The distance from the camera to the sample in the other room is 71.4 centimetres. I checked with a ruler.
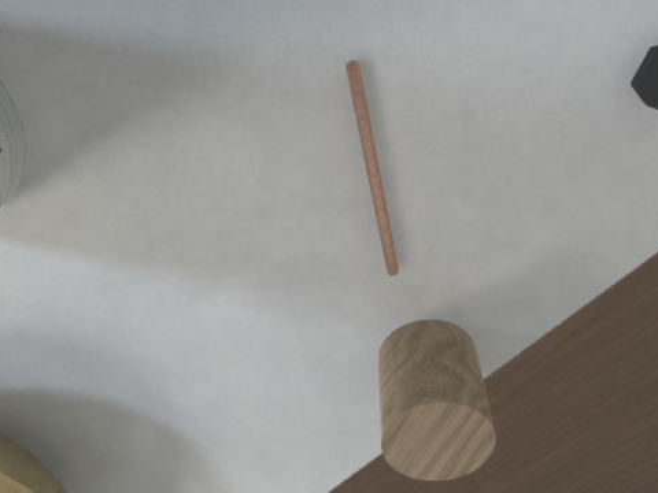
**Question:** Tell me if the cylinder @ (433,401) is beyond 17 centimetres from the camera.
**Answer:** yes

